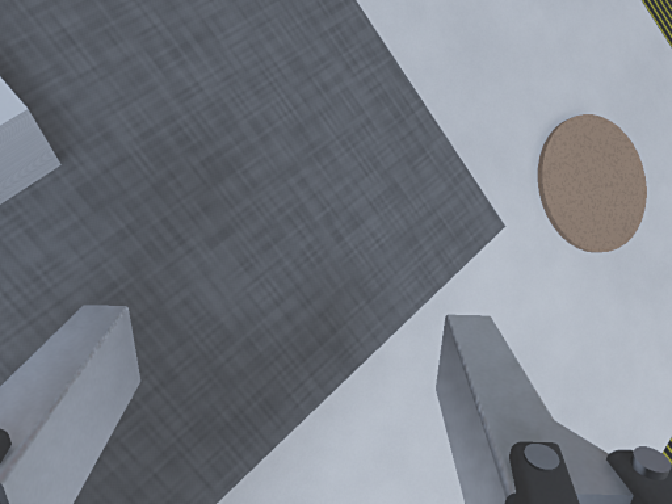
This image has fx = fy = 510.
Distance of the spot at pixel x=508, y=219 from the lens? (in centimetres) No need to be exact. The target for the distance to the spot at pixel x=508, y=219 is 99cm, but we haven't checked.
29cm
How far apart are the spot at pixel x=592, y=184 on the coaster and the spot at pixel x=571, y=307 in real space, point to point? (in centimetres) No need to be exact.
8cm
